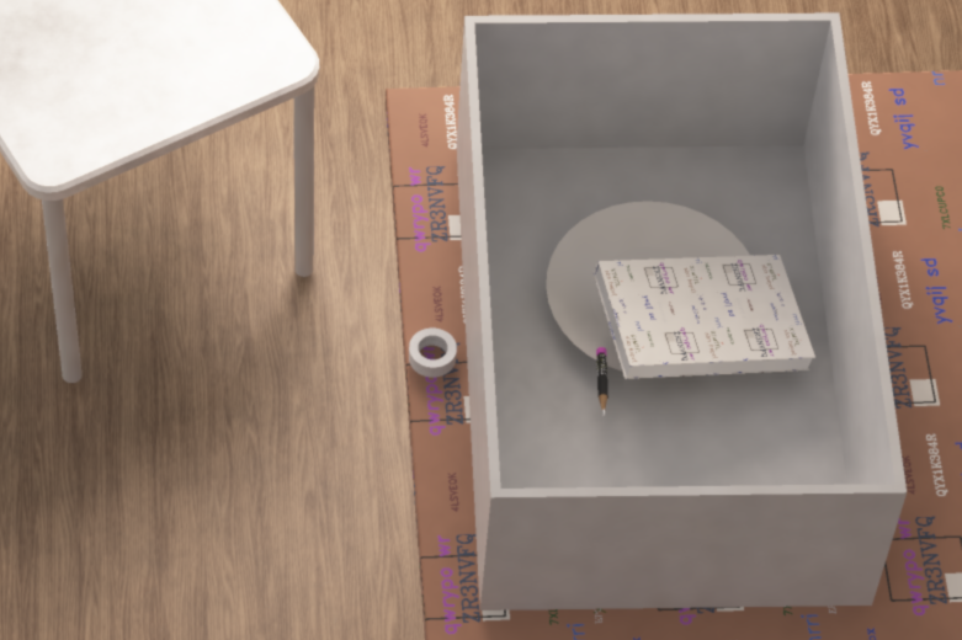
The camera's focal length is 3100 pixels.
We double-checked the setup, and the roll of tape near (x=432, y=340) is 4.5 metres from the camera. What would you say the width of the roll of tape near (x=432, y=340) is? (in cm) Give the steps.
Depth = 450.0 cm (as stated)
Edges: (409, 352), (456, 352)
Size in pixels = 456 − 409 = 47 px
Actual size = depth × size in pixels ÷ focal length = 450.0 × 47 ÷ 3100 = 6.8 cm
